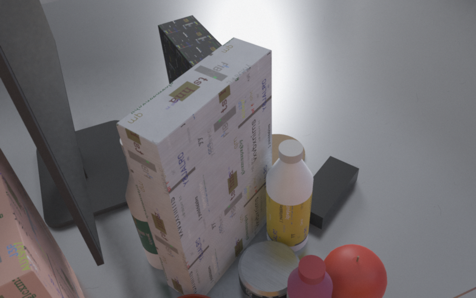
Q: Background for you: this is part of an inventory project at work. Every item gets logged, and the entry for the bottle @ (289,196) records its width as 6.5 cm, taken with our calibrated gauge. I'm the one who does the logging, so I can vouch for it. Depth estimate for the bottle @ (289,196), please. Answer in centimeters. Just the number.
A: 62.2
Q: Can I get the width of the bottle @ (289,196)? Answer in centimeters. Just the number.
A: 6.5
